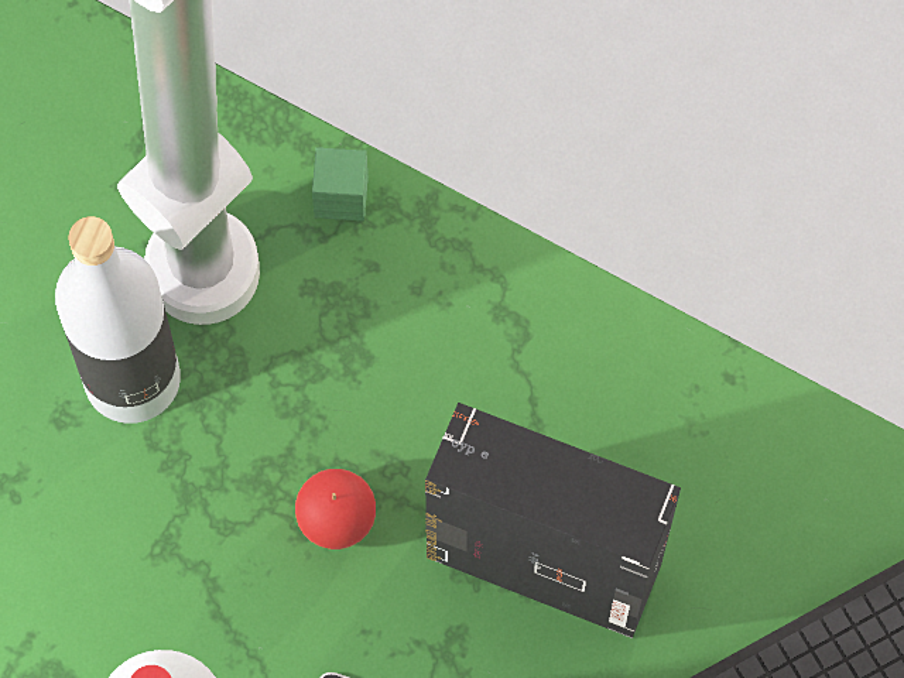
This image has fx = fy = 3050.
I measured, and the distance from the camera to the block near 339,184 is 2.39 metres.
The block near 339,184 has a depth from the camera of 2.39 metres.
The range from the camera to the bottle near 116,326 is 2.19 metres.
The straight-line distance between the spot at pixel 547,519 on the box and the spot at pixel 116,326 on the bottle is 0.34 metres.
